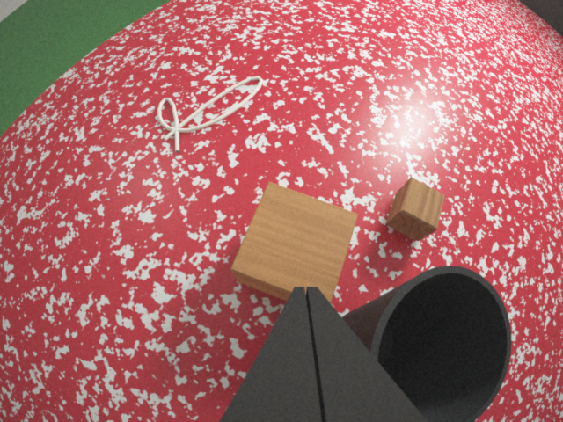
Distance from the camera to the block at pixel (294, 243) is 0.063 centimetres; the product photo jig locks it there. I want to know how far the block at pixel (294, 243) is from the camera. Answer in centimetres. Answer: I think there's been a mix-up: it looks like 14.9 centimetres, not 0.063 centimetres.
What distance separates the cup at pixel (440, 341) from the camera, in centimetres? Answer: around 13 centimetres
